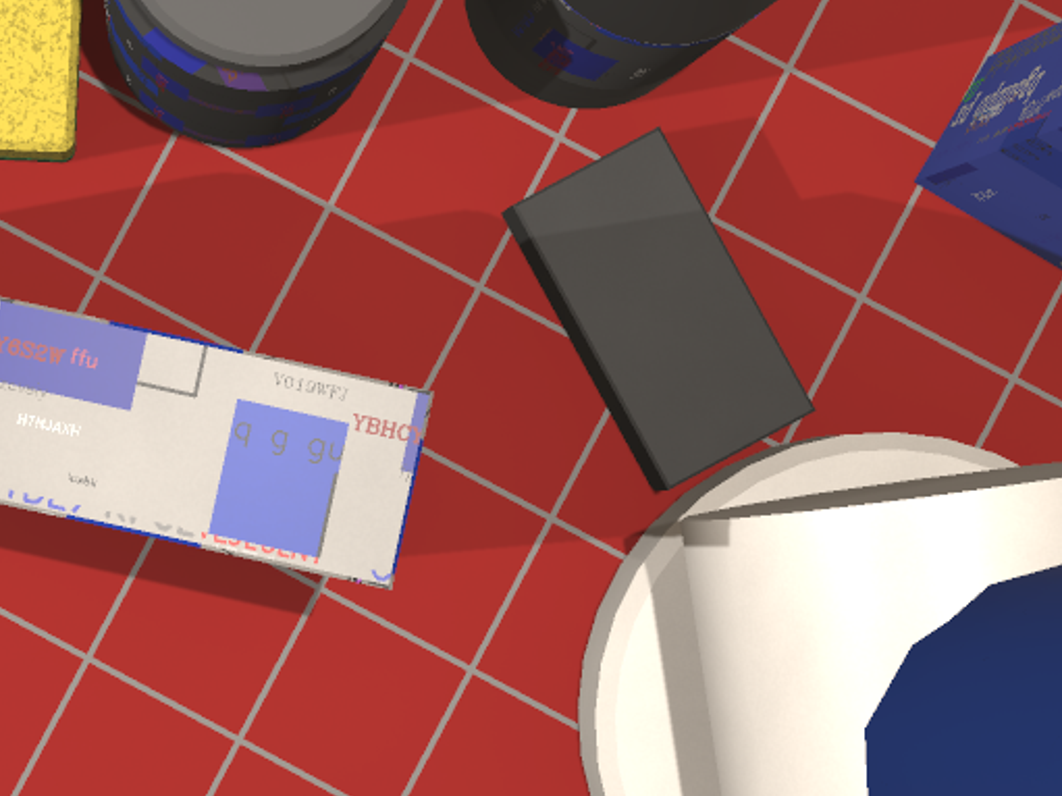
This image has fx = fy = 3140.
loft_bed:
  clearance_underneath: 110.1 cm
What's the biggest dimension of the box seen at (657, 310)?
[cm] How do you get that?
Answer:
Distance ≈ 73.7 cm
Edges: (580, 170), (735, 452)
Size in the image = √((735 − 580)² + (452 − 170)²) = 322 px
Real size = distance × size in the image ÷ focal length = 73.7 × 322 ÷ 3140 = 7.6 cm
